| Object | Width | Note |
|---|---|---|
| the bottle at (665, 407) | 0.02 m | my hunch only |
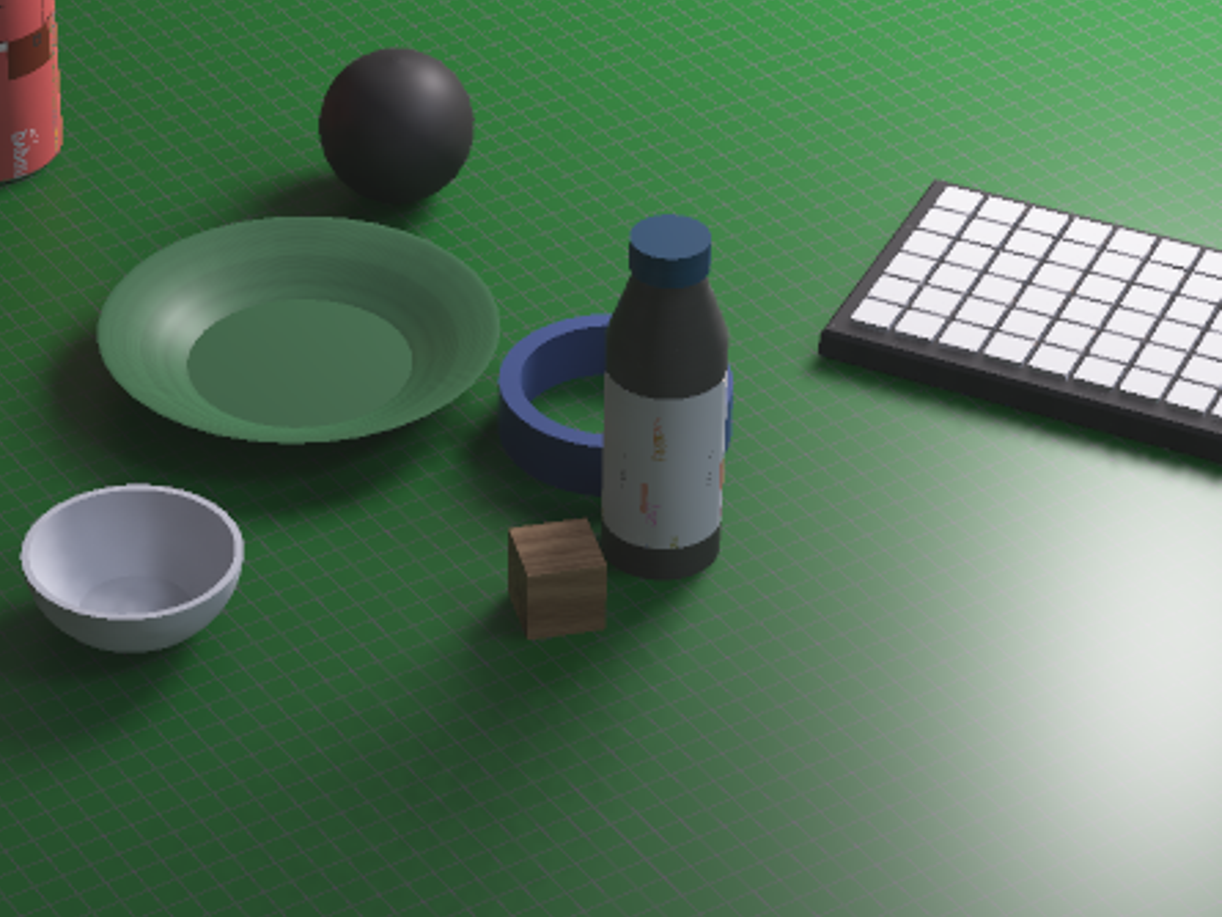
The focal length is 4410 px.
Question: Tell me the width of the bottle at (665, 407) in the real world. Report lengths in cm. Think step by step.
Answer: Depth: about 163.9 cm
Opposite edges: (604, 395), (725, 398)
Apparent size = sqrt((725 - 604)^2 + (398 - 395)^2) = 121 px
True size = depth * apparent size / focal length = 163.9 * 121 / 4410 = 4.5 cm
